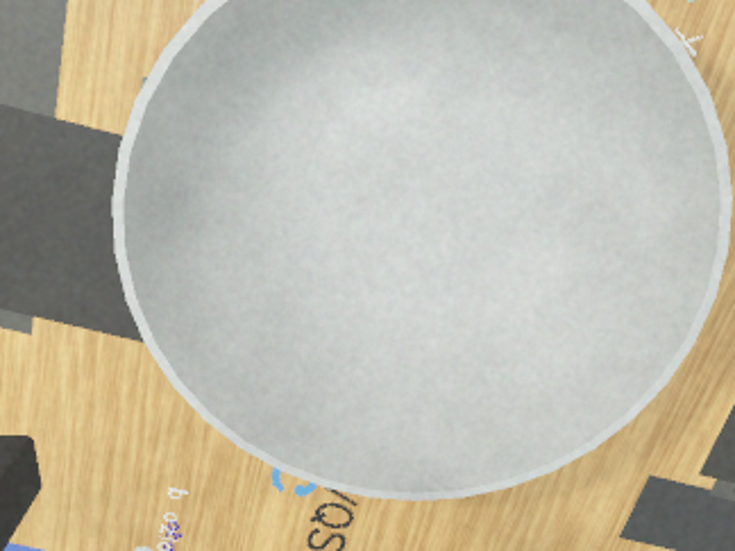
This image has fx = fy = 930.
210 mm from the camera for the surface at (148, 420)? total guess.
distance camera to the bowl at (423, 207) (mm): 300
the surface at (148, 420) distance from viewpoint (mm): 339
